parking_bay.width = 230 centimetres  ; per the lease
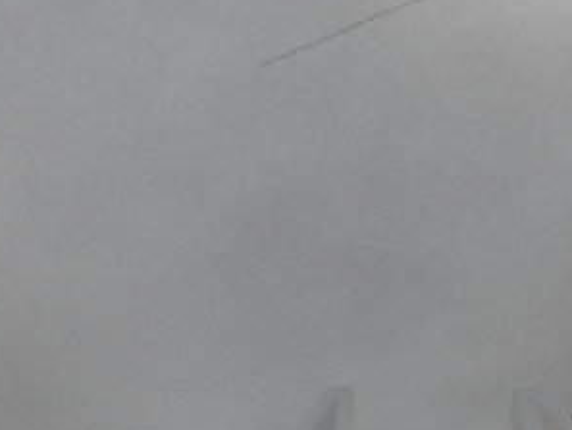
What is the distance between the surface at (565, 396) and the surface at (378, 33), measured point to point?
As the crow flies, the surface at (565, 396) to the surface at (378, 33) is 7.1 centimetres.

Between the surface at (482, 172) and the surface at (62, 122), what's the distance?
Between the surface at (482, 172) and the surface at (62, 122), the distance is 5.5 centimetres.

